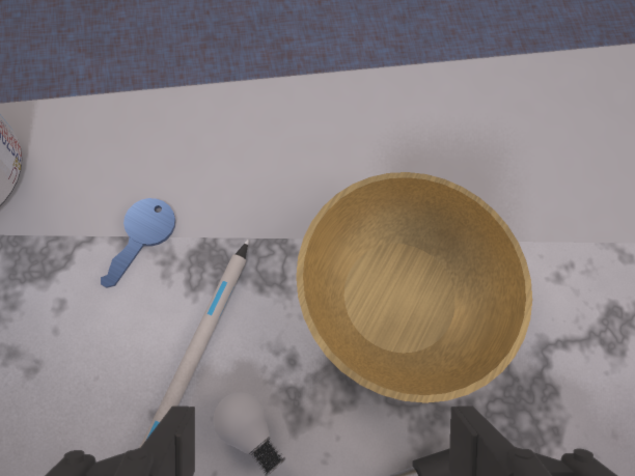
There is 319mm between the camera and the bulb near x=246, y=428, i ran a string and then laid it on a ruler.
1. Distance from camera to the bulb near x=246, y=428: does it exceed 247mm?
Yes
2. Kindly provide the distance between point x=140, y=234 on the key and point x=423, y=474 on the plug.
244mm
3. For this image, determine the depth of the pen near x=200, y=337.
355mm
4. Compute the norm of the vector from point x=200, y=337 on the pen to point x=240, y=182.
122mm
